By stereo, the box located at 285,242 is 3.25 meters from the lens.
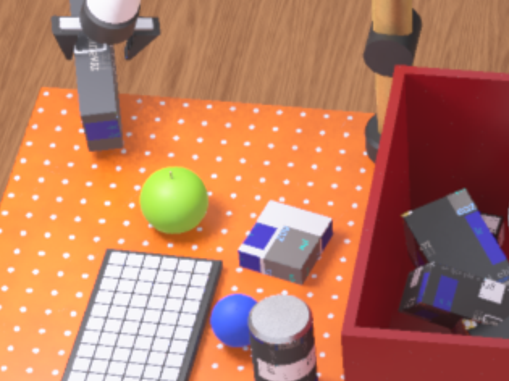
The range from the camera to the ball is 3.13 meters.
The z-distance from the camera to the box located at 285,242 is 3.25 meters.
